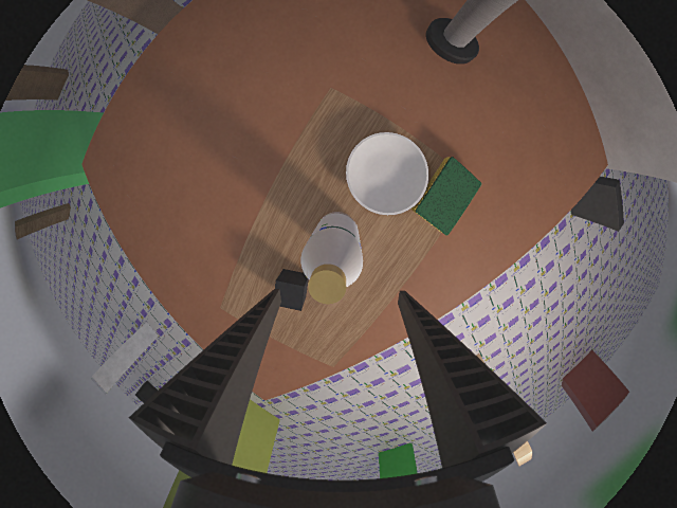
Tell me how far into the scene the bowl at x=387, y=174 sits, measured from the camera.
30.9cm
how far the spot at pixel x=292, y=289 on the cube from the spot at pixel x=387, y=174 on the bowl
21.8cm
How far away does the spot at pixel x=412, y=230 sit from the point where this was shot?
33.9cm
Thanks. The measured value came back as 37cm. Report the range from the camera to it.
37cm
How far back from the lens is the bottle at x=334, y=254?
21.6cm
